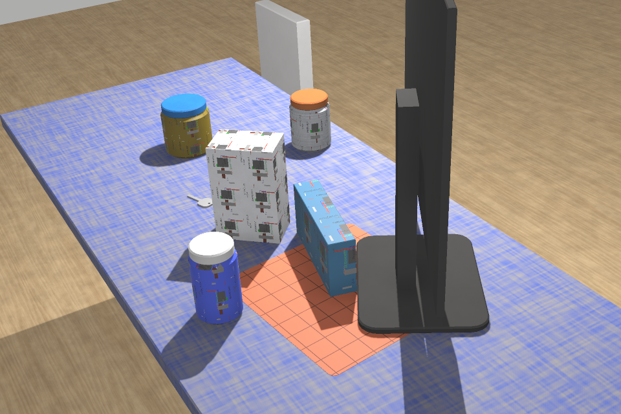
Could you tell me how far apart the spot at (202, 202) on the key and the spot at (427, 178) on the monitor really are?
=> Around 0.547 m
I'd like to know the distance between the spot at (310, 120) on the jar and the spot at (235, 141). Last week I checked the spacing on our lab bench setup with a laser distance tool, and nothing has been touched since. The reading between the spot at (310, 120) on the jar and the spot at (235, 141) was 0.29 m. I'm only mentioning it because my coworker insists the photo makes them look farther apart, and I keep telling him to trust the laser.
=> 0.29 m
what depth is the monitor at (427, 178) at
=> Around 0.906 m
